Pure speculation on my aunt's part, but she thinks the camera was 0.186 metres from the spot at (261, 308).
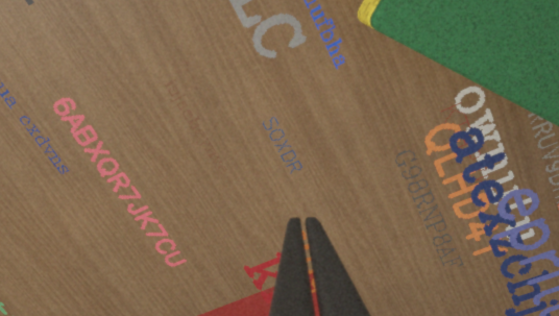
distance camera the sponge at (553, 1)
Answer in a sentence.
The sponge at (553, 1) has a depth from the camera of 0.124 metres.

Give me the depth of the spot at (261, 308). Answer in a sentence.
The camera sees the spot at (261, 308) at a depth of 0.21 metres.

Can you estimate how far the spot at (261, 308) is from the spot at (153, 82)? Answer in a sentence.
The segment joining the spot at (153, 82) and the spot at (261, 308) has a length of 0.125 metres.

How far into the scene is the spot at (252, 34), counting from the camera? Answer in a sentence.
The distance between the lens and the spot at (252, 34) is 0.151 metres.

